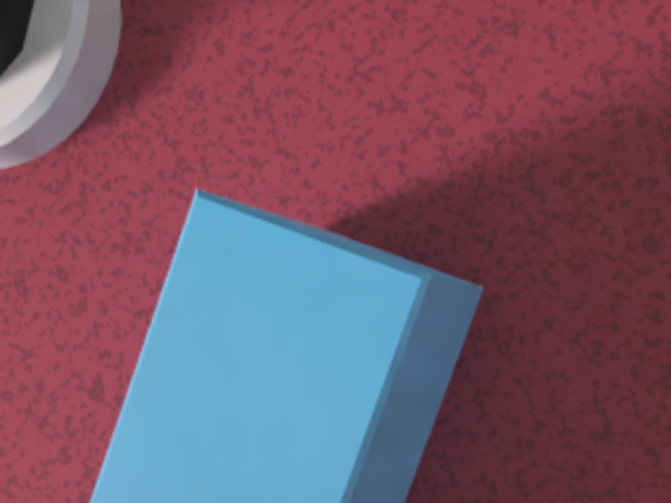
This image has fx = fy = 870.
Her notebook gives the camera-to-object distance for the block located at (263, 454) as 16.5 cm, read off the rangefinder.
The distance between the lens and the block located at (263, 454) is 16.5 cm.
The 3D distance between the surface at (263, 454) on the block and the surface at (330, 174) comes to 10.4 cm.
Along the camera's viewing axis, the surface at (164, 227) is 26.3 cm out.
